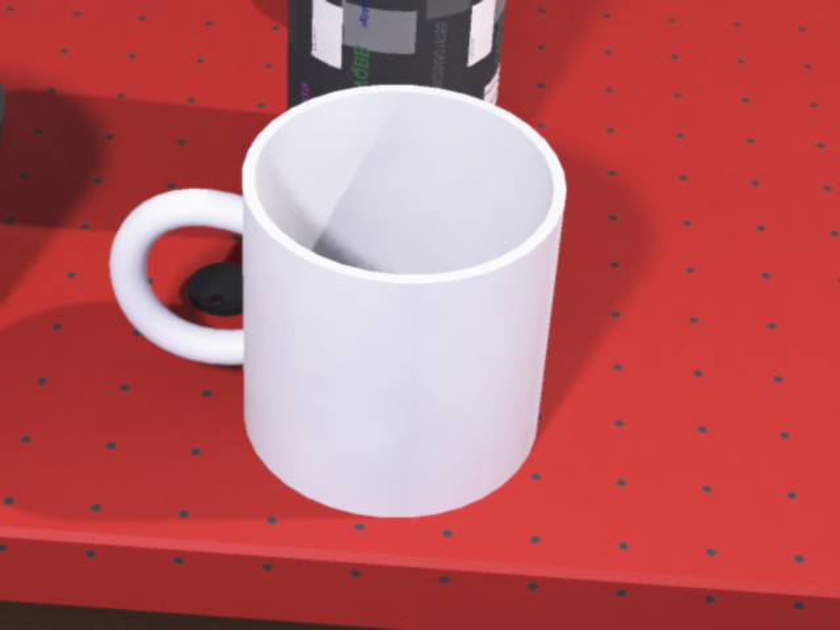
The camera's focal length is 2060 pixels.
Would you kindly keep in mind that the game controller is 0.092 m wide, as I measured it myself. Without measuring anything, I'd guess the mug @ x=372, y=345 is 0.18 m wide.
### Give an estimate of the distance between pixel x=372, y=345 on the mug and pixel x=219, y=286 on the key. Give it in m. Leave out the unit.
0.117

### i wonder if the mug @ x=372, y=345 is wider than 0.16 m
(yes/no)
No.

